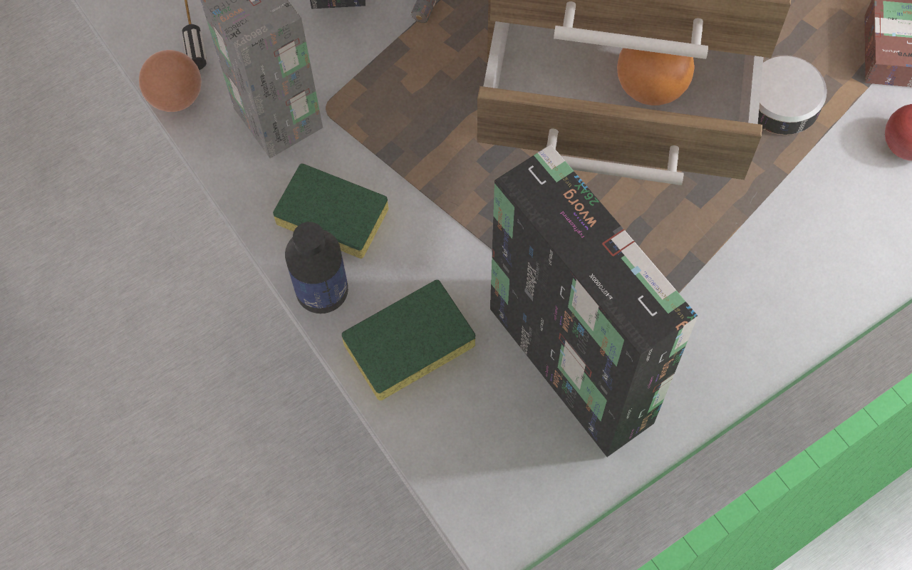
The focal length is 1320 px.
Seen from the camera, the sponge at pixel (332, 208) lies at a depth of 138 centimeters.
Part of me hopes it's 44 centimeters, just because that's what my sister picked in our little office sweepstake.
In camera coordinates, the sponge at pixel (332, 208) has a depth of 138 centimeters.
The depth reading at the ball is 141 centimeters.
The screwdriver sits 148 centimeters from the camera.
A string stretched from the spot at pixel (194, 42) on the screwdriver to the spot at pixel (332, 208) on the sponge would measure 27 centimeters.
